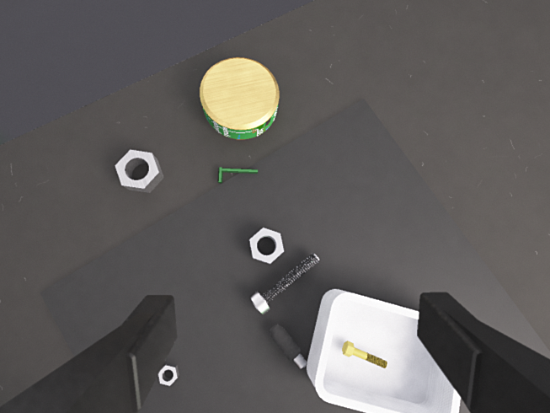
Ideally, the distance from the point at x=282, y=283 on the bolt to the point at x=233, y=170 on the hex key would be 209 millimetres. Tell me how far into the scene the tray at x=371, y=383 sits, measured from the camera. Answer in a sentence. It's about 319 millimetres away.
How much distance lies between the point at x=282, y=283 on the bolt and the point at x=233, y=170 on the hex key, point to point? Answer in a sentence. That's roughly 132 millimetres.
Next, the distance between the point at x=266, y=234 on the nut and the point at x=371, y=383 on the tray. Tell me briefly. 184 millimetres
